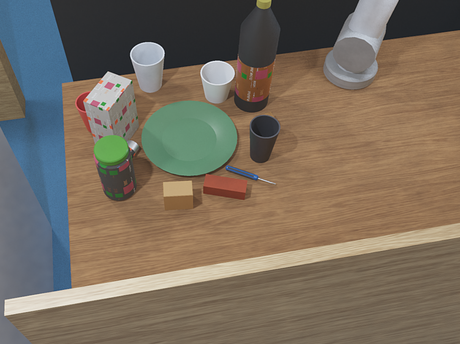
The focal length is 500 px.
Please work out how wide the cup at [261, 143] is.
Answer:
Edge to edge, the cup at [261, 143] spans 5.9 centimeters.
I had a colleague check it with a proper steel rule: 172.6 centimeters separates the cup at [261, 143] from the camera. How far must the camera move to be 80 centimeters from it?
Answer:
Going by the figure you gave, it's 92.6 centimeters.
